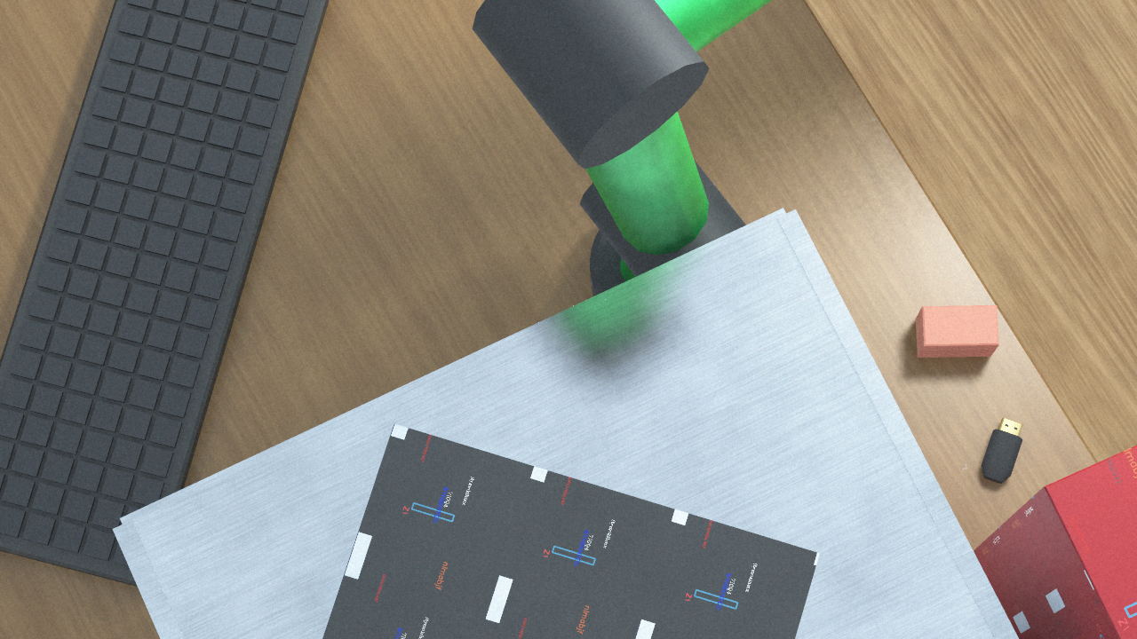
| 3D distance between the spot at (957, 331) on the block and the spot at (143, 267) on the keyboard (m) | 0.5 |
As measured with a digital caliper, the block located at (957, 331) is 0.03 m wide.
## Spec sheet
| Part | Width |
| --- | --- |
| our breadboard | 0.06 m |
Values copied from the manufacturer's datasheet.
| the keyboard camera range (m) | 1.45 |
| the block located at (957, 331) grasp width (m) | 0.03 |
